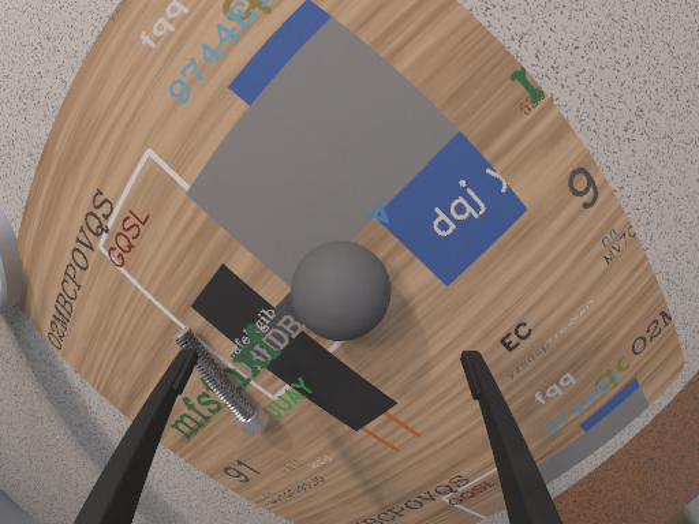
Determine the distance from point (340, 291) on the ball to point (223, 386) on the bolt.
around 4 inches
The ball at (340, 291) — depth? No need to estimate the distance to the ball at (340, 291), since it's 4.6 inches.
4.6 inches
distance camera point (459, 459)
around 7.7 inches
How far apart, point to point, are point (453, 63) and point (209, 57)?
around 4.1 inches
